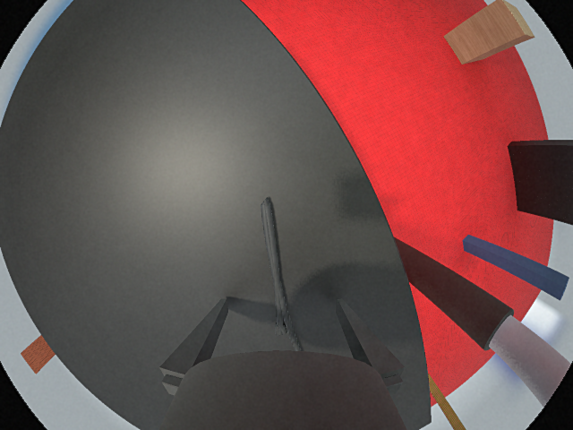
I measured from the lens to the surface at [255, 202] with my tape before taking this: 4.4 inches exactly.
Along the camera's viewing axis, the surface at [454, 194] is 37.4 inches out.
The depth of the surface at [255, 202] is 4.4 inches.
